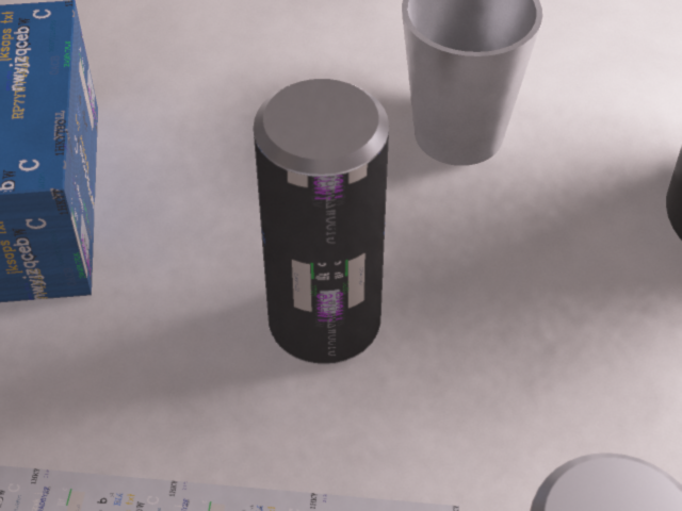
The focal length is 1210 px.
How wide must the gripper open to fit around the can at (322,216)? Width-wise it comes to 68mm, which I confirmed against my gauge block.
68mm
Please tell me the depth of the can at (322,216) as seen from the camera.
631mm
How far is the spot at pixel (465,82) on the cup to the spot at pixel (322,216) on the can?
194mm
